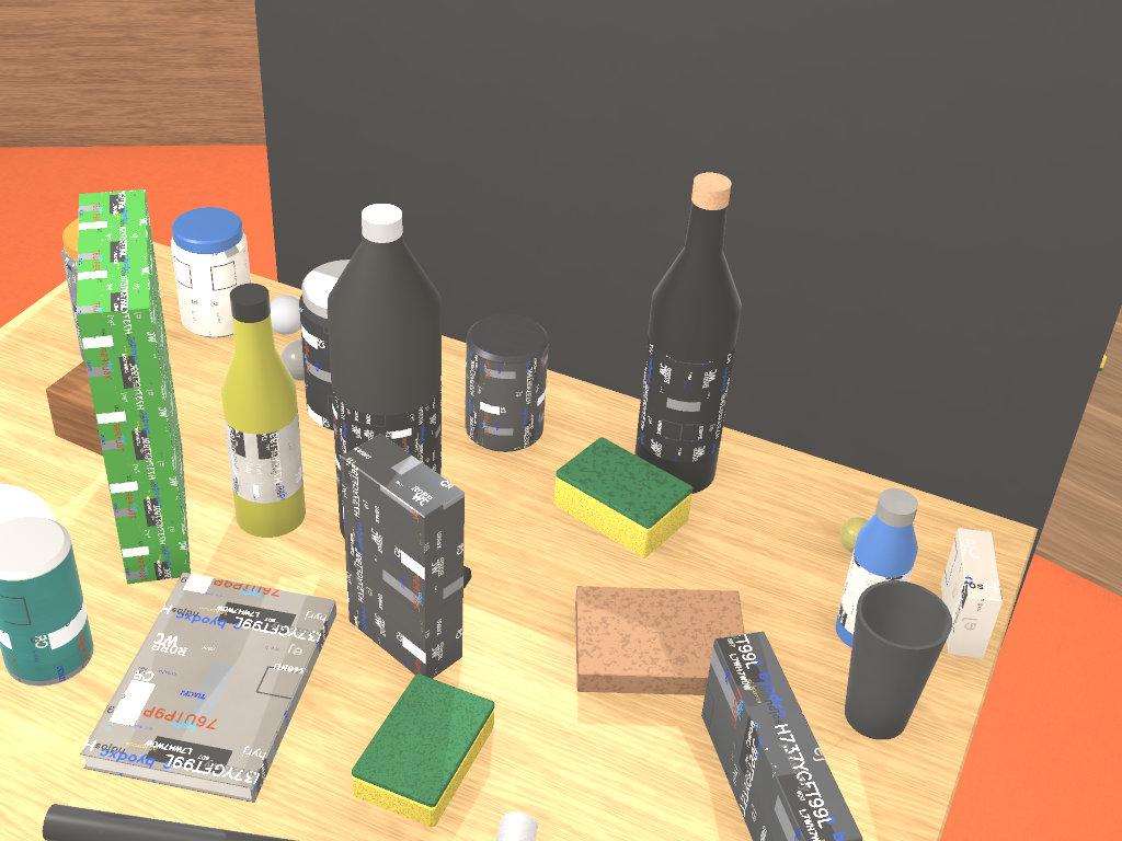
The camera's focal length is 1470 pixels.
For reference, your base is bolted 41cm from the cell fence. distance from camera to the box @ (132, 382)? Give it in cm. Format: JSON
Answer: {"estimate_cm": 108.6}
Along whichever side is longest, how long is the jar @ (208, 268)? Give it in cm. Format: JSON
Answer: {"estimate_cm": 12.8}
